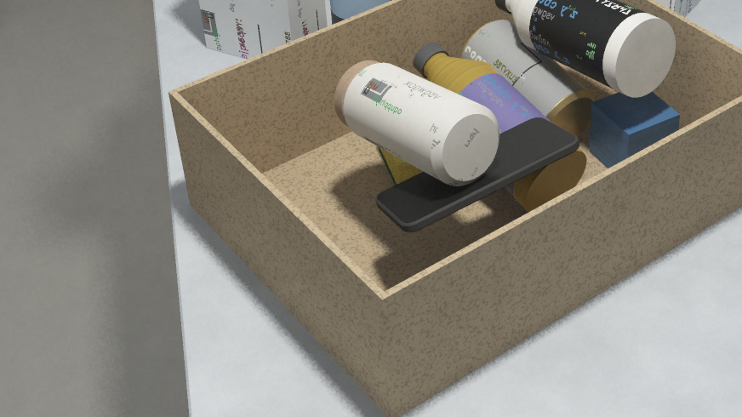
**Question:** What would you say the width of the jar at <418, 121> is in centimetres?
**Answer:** 6.1

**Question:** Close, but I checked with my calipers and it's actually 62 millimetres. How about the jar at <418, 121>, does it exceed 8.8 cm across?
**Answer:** No.

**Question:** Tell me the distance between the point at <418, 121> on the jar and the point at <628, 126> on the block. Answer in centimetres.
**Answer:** 22.9

